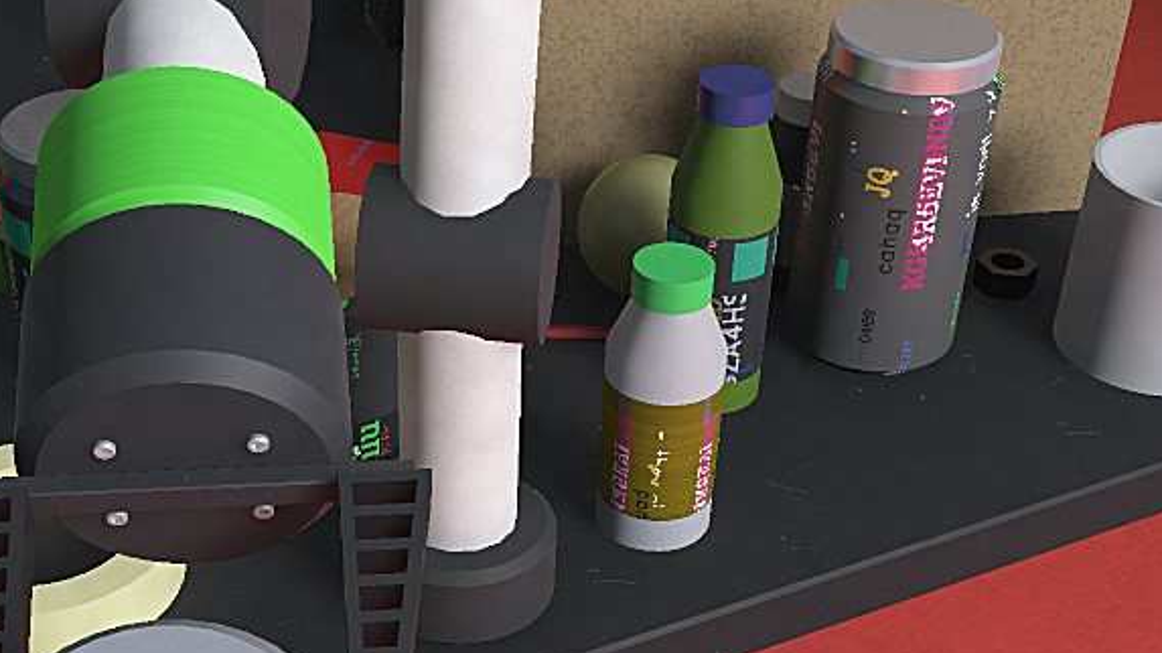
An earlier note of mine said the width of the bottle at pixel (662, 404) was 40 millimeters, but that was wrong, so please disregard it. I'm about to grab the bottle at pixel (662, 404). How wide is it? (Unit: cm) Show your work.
Distance from the camera ≈ 71.8 cm
Edges: (603, 391), (721, 402)
Apparent span = √((721 - 603)² + (402 - 391)²) = 119 px
Focal length ≈ 1910 px
True span = distance from the camera · apparent span / focal length = 71.8 · 119 / 1910 = 4.5 cm
